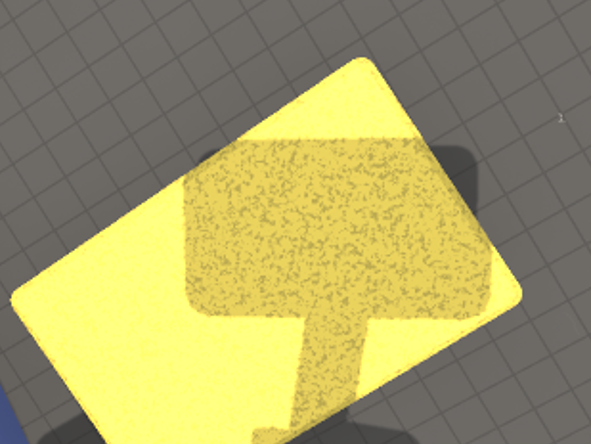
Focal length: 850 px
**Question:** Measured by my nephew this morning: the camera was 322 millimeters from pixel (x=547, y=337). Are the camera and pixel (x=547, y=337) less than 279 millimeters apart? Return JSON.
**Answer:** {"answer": false}

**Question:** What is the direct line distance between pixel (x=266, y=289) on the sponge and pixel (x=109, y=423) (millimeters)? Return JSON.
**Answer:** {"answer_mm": 74}

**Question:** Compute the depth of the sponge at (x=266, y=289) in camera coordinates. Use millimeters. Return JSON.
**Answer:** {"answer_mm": 286}

